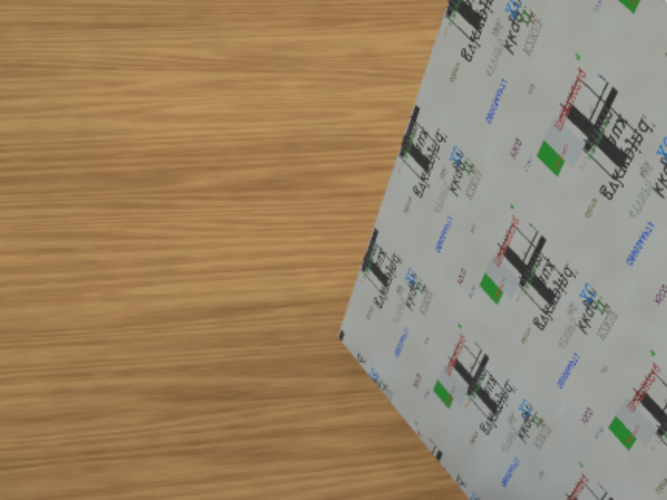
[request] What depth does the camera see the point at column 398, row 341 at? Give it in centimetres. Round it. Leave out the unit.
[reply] 65
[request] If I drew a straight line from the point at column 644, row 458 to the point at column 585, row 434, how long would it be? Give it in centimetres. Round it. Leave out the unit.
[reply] 3
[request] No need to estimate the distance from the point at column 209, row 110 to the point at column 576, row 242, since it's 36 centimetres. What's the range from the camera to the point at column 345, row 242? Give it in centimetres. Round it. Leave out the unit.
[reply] 81
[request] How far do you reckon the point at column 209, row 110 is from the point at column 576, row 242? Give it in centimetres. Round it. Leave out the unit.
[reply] 36
